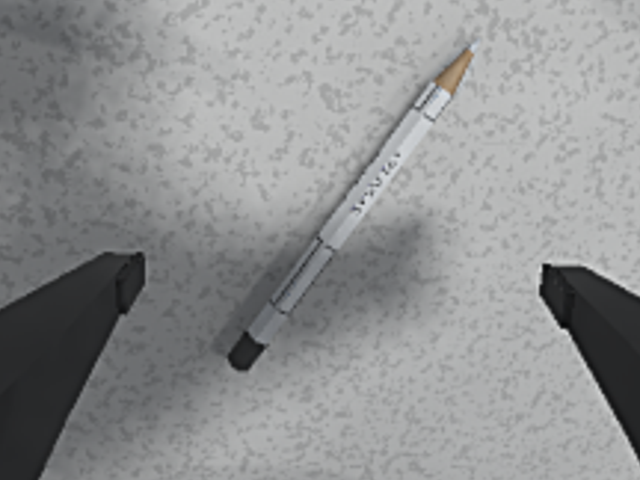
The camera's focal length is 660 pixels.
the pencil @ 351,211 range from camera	19 centimeters
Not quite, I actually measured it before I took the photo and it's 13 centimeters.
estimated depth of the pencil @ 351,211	13 centimeters
